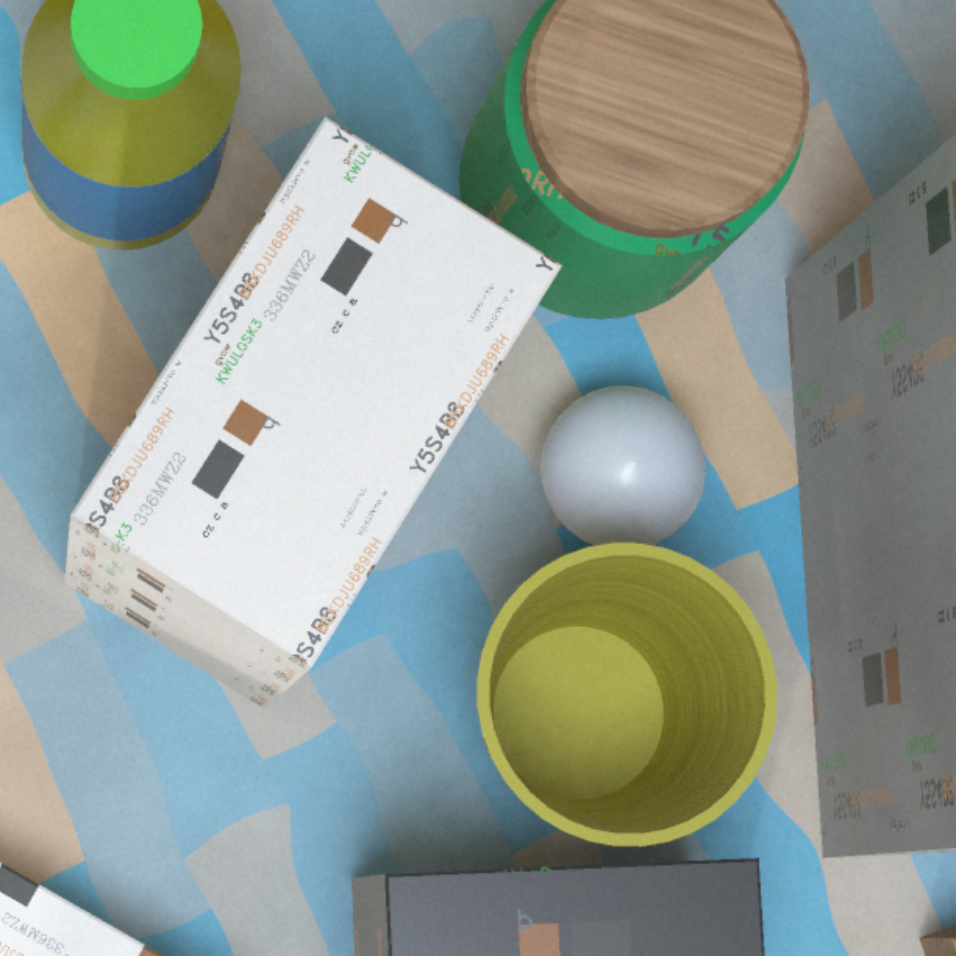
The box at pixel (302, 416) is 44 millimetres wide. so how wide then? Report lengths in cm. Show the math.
Physical size = 4.4 cm (as stated)
No estimate is needed, so the answer is 4.4 cm.
